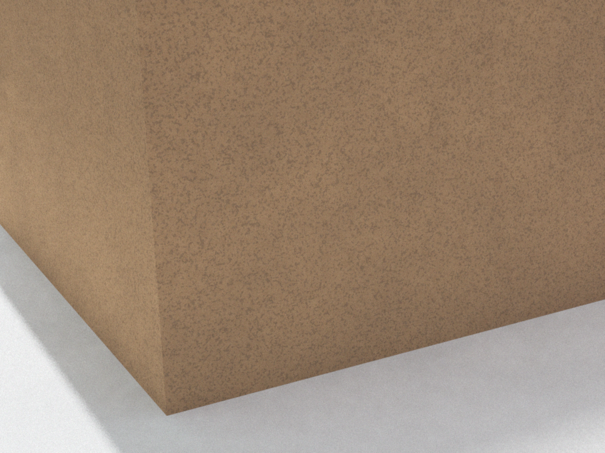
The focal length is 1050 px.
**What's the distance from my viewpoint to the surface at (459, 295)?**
Approximately 0.631 metres

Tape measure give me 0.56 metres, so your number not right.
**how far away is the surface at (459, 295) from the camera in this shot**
0.56 metres

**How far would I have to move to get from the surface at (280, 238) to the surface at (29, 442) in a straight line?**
Approximately 0.147 metres

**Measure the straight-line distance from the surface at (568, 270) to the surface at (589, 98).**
Approximately 0.098 metres

